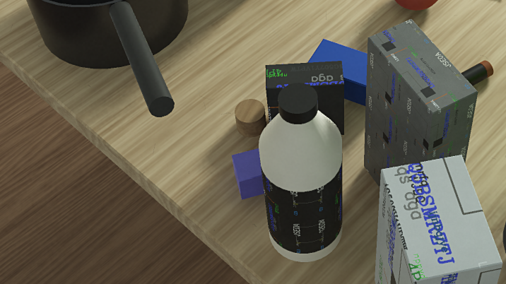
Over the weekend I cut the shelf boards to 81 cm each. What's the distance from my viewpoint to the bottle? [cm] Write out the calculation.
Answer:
Actual span ~ 6.4 cm
Edges: (261, 172), (341, 172)
Apparent span = 341 - 261 = 80 px
Focal length ~ 830 px
Depth = focal length * actual span / apparent span = 830 * 6.4 / 80 = 66.4 cm
